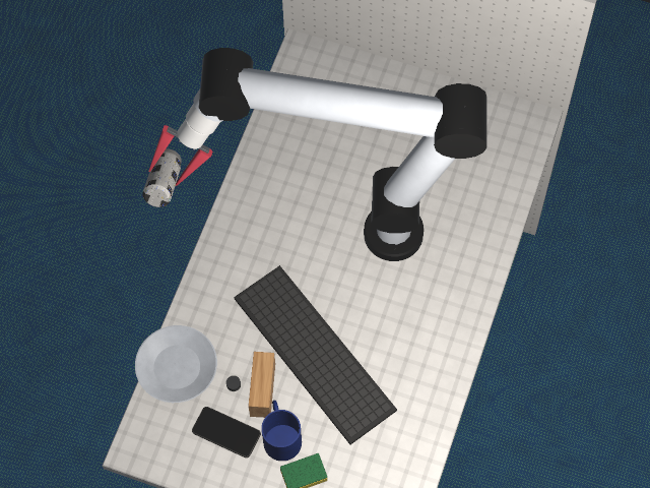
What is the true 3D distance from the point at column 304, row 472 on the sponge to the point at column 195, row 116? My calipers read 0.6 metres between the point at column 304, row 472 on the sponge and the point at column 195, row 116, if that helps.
0.6 metres
